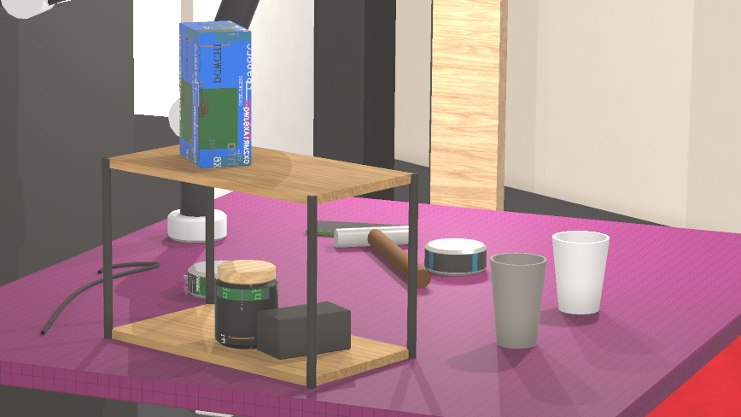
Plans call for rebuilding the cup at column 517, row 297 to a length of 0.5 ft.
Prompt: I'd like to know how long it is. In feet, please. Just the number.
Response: 0.4

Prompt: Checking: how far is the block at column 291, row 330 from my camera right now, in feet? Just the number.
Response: 10.2

